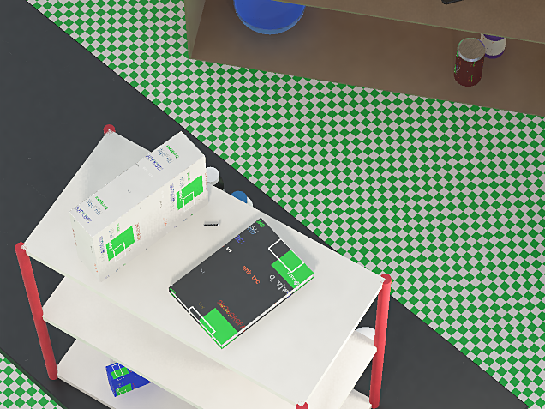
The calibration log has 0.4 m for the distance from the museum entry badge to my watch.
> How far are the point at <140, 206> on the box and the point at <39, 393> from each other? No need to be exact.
Somewhere around 1.7 m.
